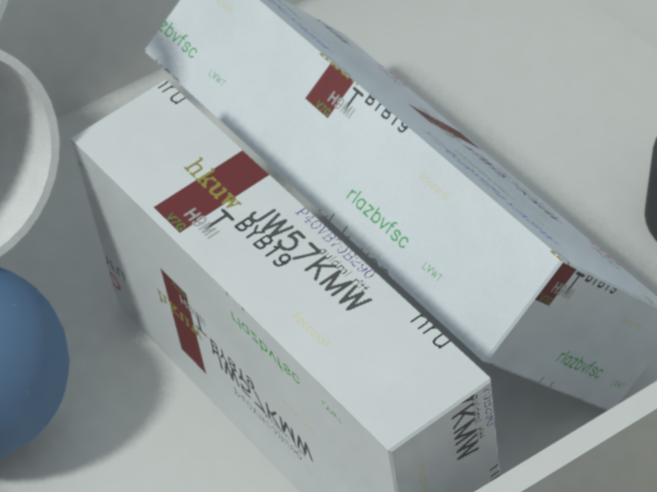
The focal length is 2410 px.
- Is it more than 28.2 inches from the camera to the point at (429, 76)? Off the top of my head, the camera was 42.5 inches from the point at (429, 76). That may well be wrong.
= yes
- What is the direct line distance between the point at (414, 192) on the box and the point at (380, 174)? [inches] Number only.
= 0.6
